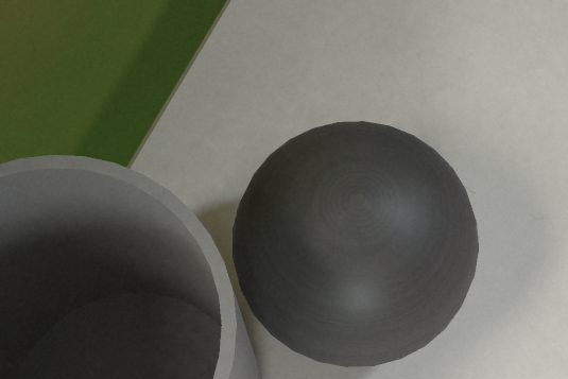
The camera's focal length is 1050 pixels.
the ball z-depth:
25.2 cm
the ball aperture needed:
6.4 cm
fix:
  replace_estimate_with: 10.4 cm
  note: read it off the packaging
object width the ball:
10.4 cm
